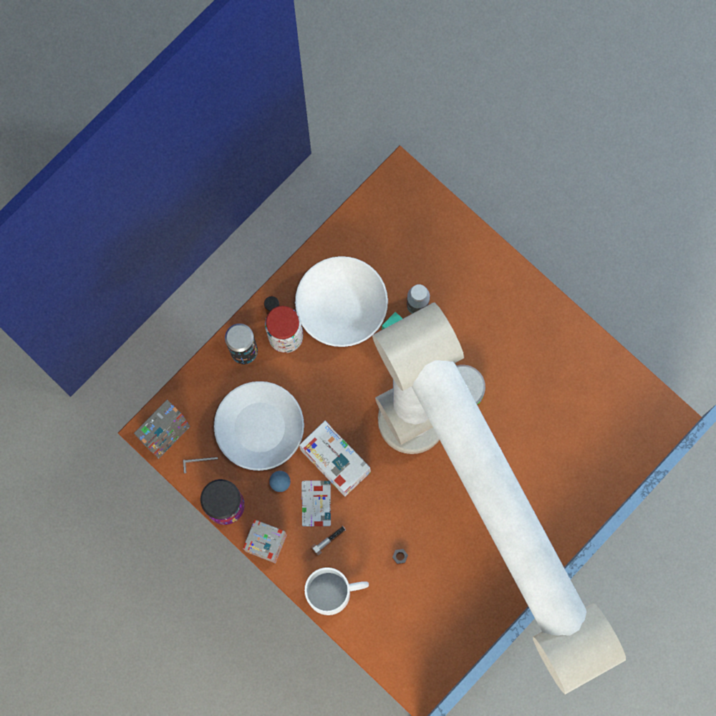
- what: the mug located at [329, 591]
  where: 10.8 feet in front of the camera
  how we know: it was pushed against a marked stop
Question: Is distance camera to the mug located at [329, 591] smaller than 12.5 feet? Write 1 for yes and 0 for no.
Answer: 1

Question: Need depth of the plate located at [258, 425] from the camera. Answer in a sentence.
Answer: The camera is 11 feet from the plate located at [258, 425].

